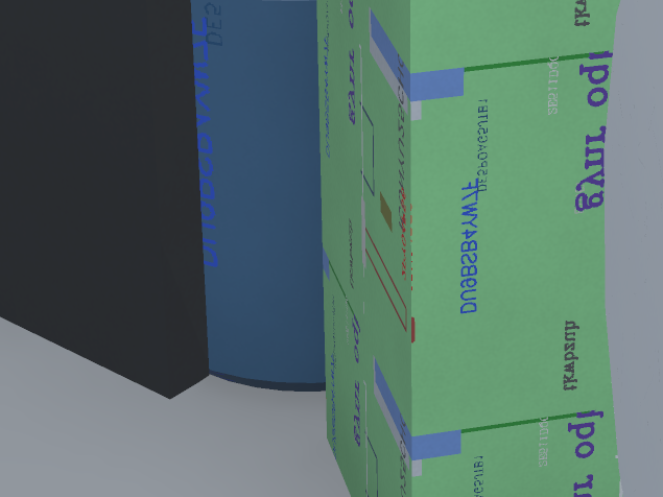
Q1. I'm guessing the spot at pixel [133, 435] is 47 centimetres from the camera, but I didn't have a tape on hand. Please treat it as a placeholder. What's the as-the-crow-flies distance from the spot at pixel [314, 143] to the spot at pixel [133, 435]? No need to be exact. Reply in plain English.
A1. The 3D distance between the spot at pixel [314, 143] and the spot at pixel [133, 435] comes to 7 centimetres.

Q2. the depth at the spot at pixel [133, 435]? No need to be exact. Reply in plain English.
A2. Along the camera's viewing axis, the spot at pixel [133, 435] is 50 centimetres out.

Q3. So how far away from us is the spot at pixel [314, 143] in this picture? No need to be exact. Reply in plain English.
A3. The distance from the camera to the spot at pixel [314, 143] is 47 centimetres.

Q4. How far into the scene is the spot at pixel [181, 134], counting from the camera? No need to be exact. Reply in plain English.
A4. In camera coordinates, the spot at pixel [181, 134] has a depth of 32 centimetres.

